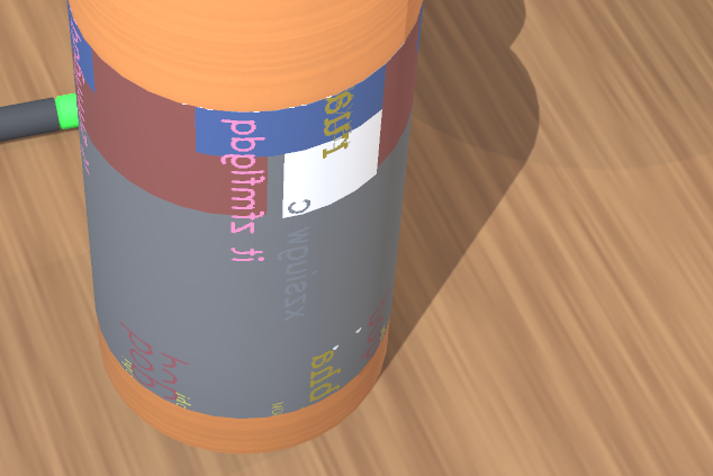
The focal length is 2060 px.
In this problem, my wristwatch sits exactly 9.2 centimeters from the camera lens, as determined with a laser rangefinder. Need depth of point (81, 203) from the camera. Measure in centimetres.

Approximately 49.2 cm

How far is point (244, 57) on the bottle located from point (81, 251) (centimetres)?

Approximately 14.7 cm

